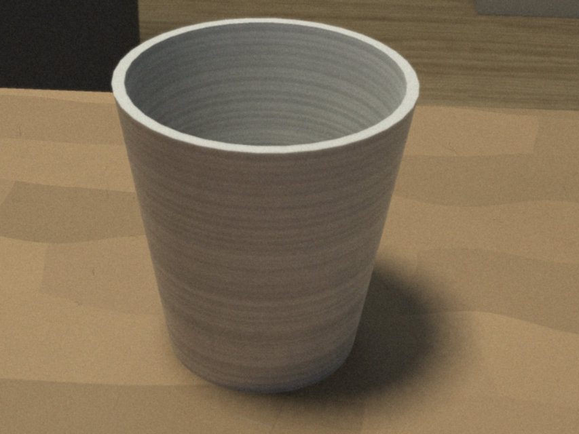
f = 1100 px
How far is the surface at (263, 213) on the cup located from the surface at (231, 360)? ~52mm.
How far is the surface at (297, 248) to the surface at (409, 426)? ~60mm.
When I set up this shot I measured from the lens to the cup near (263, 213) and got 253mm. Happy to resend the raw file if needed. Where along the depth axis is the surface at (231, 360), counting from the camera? ~288mm.
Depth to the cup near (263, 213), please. 253mm.
